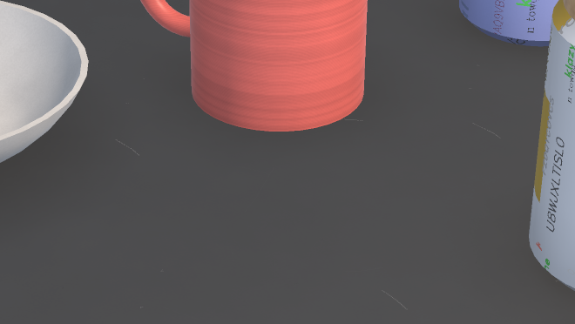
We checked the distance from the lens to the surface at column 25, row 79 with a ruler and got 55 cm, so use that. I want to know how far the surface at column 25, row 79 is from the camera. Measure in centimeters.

55

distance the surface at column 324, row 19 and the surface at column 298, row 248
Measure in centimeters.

8

